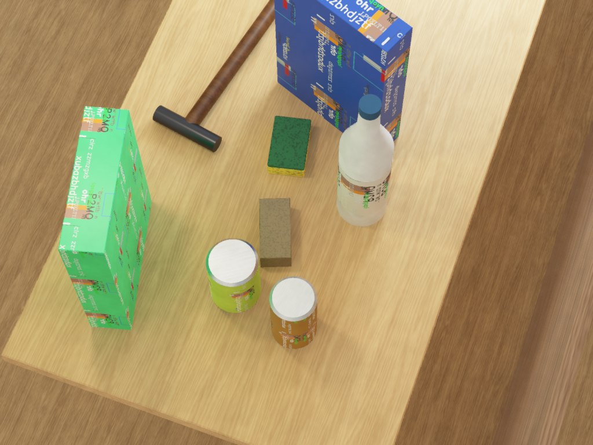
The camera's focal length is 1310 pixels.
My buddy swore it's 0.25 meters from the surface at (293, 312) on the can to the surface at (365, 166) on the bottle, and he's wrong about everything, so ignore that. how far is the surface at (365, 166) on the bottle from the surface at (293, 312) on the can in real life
0.22 meters

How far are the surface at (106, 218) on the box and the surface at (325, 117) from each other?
0.49 meters

